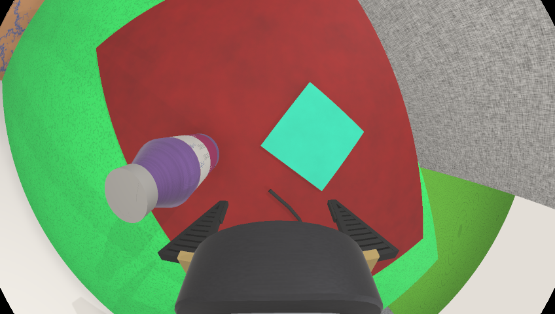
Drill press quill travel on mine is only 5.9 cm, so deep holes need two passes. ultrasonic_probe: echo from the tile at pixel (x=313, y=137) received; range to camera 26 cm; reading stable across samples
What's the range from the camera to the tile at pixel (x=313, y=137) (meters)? 0.26
